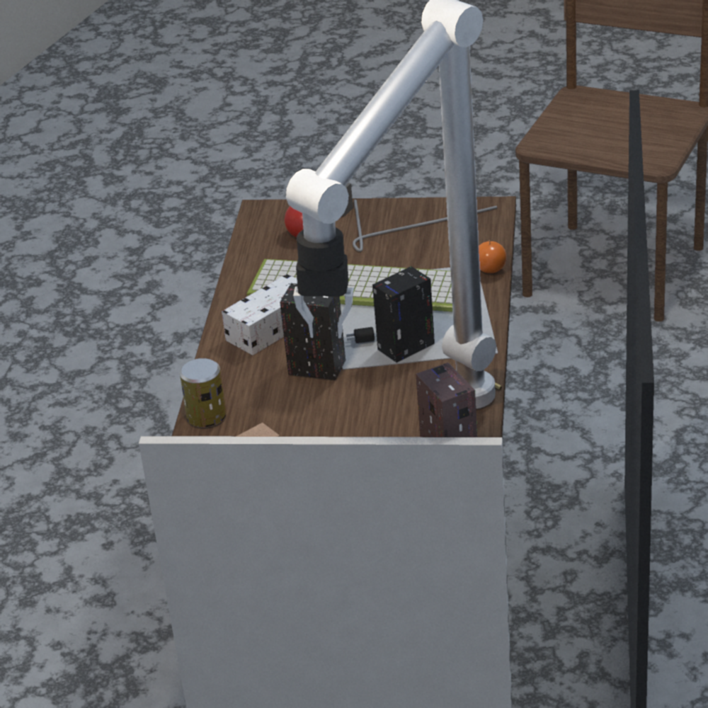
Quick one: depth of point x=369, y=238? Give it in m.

Around 3.86 m

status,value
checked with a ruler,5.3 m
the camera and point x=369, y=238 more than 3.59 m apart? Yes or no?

Yes

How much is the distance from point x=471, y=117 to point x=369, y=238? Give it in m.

Around 1.18 m

